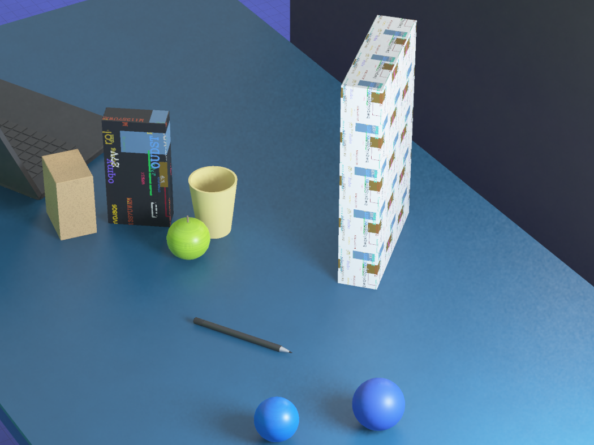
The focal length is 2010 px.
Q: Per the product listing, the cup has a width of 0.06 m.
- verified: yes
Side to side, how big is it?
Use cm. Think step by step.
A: Physical size = 6.0 cm (your figure)
There's nothing to calculate: the width is 6.0 cm.
